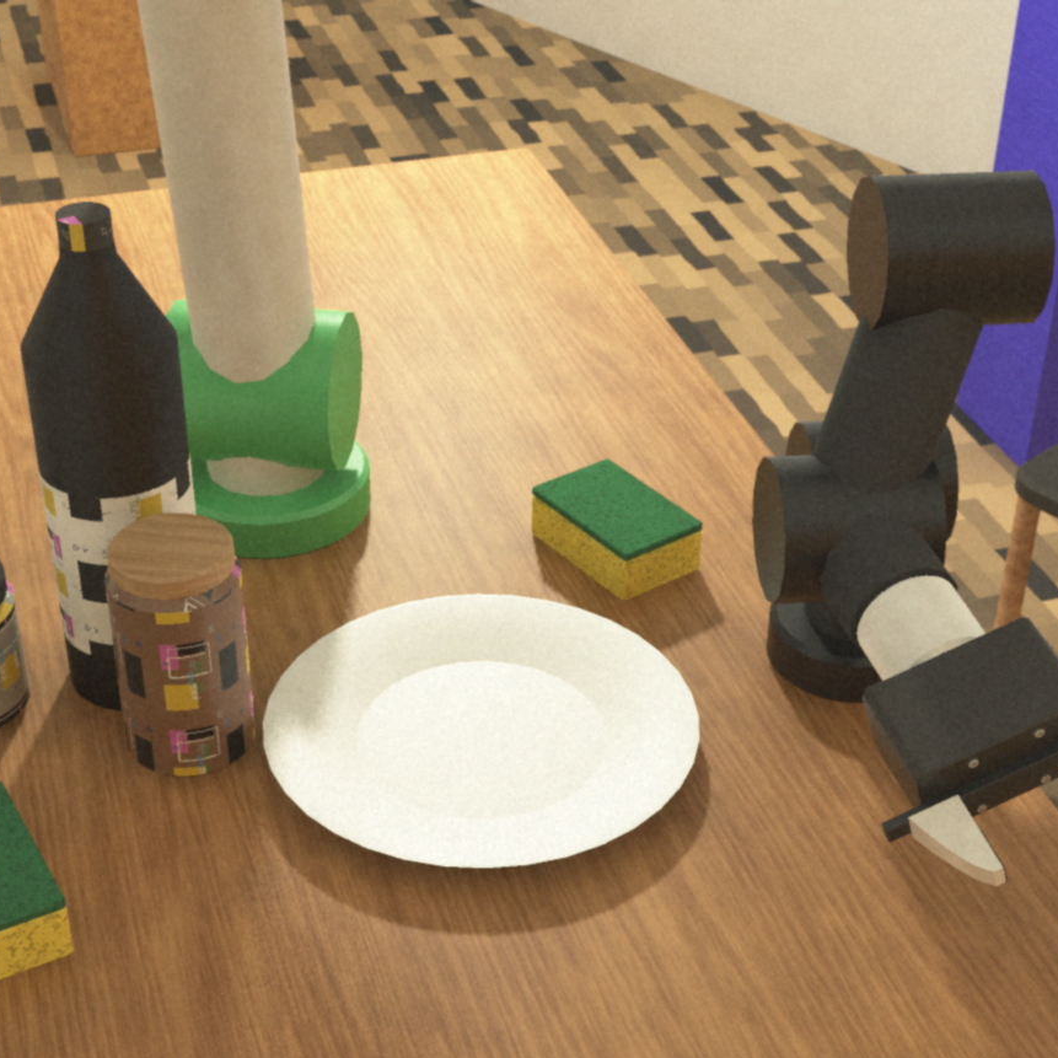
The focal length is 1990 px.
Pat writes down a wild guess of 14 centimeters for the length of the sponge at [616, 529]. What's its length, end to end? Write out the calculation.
Distance ≈ 135.8 cm
Edges: (546, 481), (683, 575)
Apparent size = √((683 − 546)² + (575 − 481)²) = 166 px
True size = distance × apparent size ÷ focal length = 135.8 × 166 ÷ 1990 = 11.3 cm
